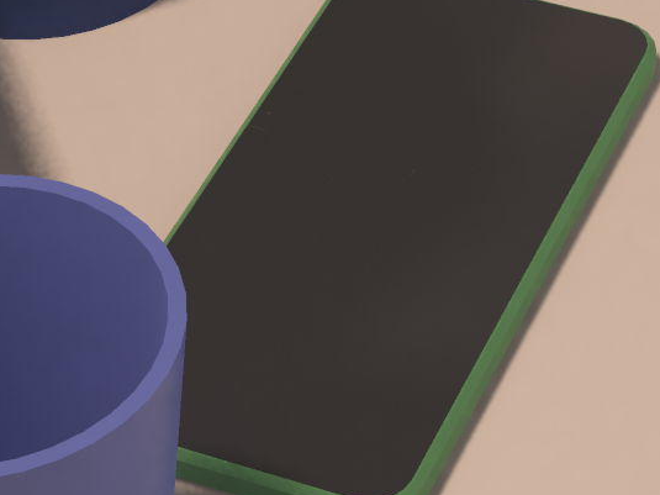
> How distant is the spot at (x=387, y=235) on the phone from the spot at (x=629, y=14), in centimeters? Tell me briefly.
Just about 9.7cm.
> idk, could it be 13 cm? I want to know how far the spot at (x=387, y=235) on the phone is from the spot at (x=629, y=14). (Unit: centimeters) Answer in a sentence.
I get 9.7cm.
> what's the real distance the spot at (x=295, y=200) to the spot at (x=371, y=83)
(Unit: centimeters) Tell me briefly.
Roughly 4cm.
